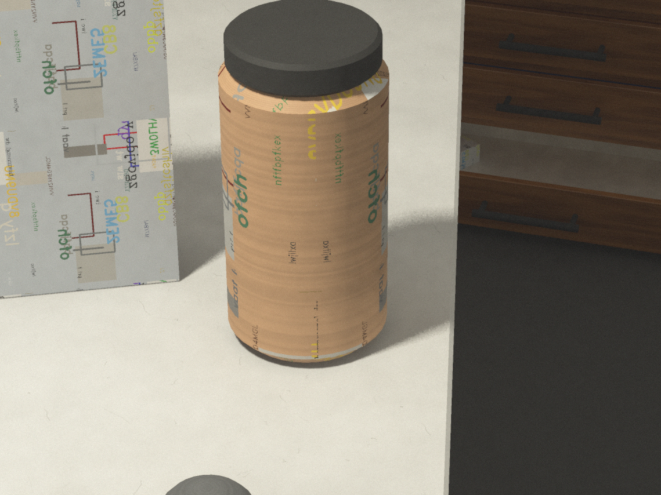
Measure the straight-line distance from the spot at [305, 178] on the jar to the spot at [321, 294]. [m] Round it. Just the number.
0.06
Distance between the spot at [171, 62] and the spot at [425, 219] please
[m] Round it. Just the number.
0.22
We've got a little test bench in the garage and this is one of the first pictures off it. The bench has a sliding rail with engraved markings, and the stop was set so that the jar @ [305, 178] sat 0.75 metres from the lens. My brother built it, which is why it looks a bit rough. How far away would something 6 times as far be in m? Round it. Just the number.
4.5
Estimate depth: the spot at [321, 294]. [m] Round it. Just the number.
0.78
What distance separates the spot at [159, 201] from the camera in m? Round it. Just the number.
0.83
